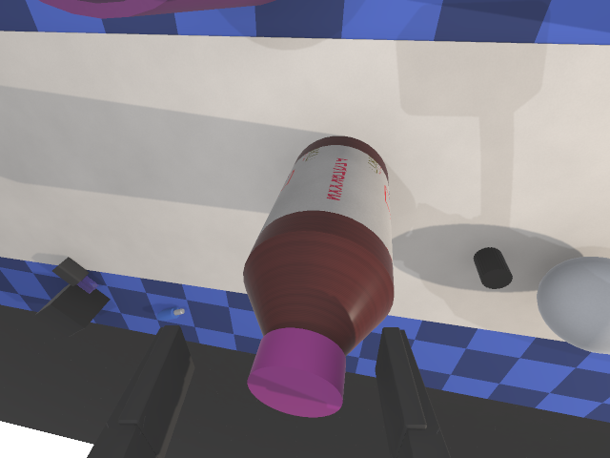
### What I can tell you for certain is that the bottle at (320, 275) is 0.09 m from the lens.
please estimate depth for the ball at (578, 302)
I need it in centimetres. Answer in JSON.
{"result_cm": 14.8}

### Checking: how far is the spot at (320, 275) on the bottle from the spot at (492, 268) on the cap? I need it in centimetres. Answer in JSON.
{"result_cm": 12.4}

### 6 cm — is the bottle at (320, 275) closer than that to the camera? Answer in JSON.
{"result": false}

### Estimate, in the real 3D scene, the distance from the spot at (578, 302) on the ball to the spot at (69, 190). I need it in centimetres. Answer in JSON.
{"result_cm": 30.6}

